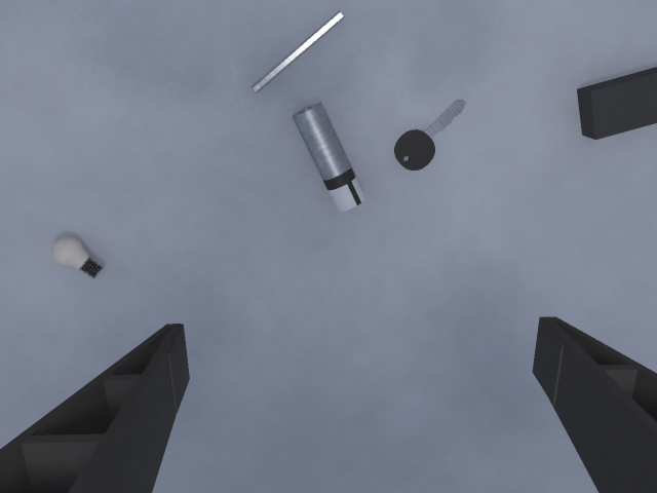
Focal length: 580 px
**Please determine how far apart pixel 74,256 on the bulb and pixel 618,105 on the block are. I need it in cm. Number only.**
36.9

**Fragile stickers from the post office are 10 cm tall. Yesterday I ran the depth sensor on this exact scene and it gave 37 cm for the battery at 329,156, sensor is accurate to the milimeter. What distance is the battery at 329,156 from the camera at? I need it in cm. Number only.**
37

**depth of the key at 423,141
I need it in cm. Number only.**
38.7

